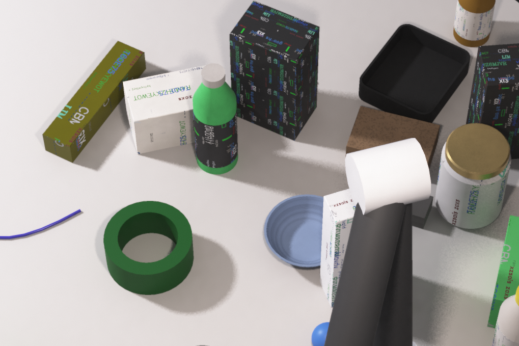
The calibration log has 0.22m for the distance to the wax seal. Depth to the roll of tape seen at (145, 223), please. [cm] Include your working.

Actual span ≈ 10.9 cm
Opposite edges: (105, 254), (192, 241)
Span in pixels = √((192 − 105)² + (254 − 241)²) = 88 px
Focal length ≈ 1580 px
Depth = focal length × actual span ÷ span in pixels = 1580 × 10.9 ÷ 88 = 195.7 cm
